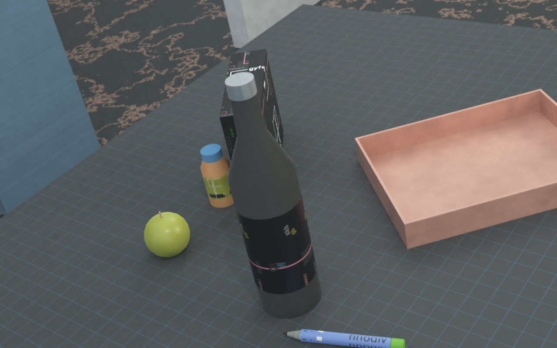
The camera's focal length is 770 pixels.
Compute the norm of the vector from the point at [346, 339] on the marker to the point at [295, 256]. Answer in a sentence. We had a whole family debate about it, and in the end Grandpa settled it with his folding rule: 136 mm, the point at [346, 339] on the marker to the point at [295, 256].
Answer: Measured in 3D, the distance from the point at [346, 339] on the marker to the point at [295, 256] is 136 mm.
